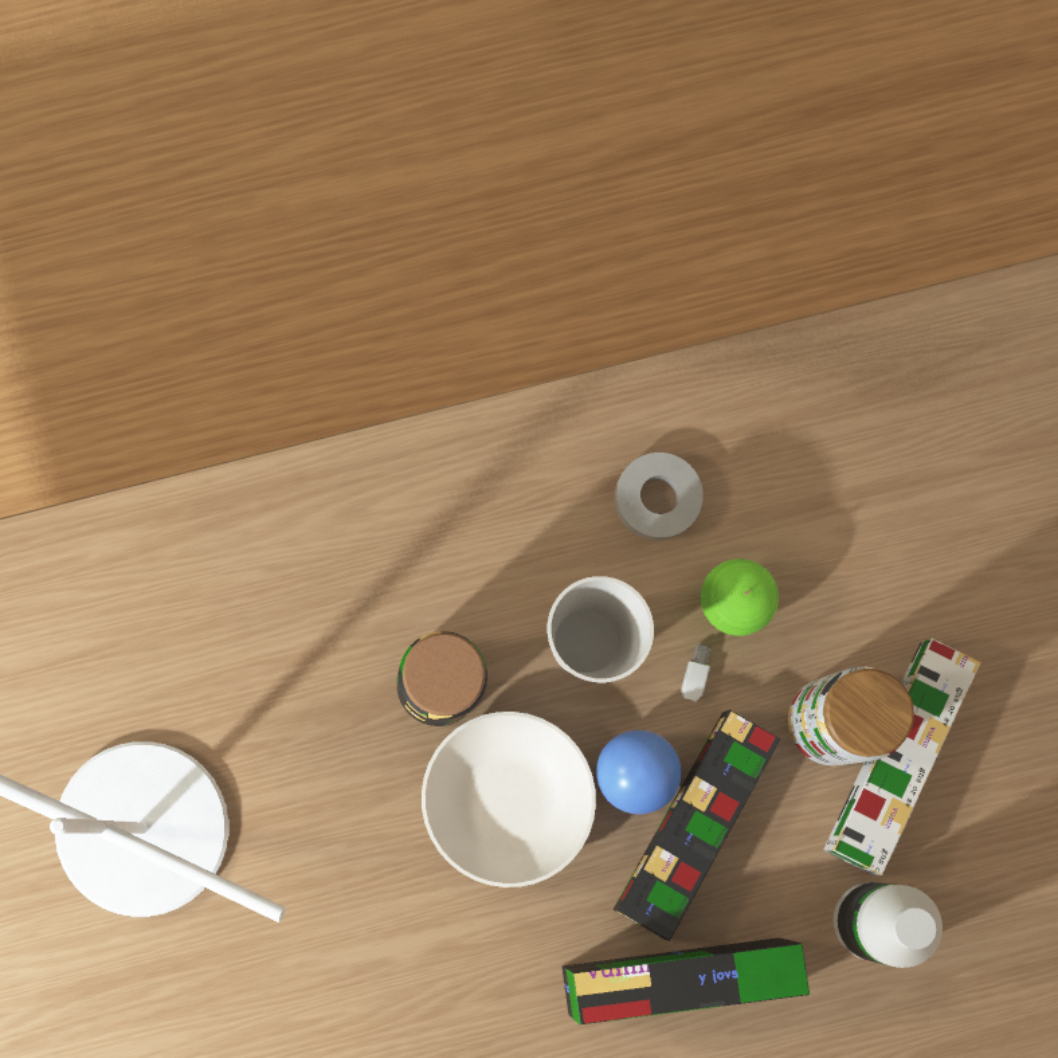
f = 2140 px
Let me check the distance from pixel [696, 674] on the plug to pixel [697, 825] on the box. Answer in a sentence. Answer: That's roughly 12 cm.
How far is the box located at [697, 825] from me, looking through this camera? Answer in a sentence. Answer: I'd estimate 169 cm.
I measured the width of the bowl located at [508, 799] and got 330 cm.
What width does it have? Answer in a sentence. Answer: Roughly 14 cm. The 330 cm figure must have the wrong number or unit.
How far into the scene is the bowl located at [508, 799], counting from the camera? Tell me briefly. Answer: 172 cm.
